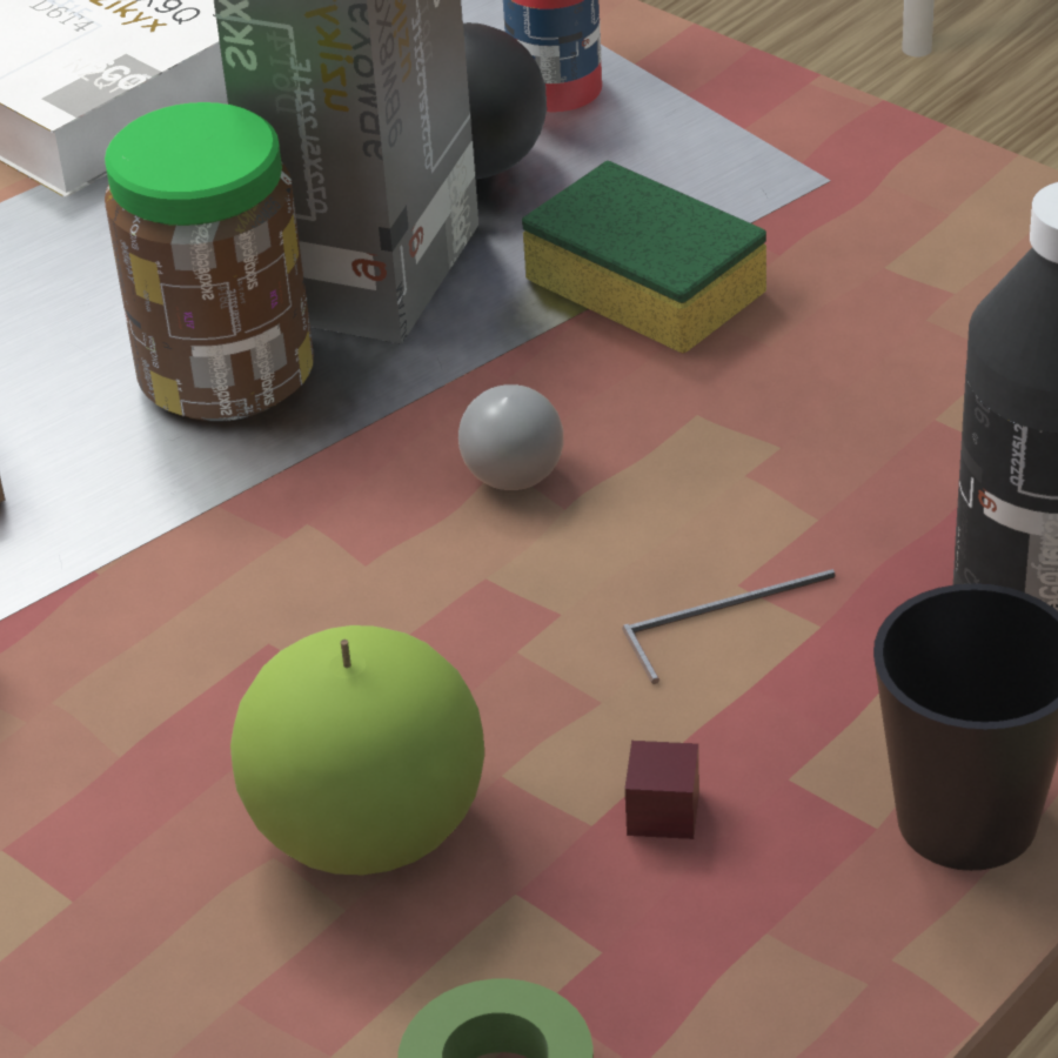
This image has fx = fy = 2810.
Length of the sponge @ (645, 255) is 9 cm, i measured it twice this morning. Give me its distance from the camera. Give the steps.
Real size ≈ 9.0 cm (from the question)
Endpoints: (541, 206), (749, 303)
Size in the image = sqrt((749 - 541)^2 + (303 - 206)^2) = 230 px
Depth = focal length * real size / size in the image = 2810 * 9.0 / 230 = 110.0 cm
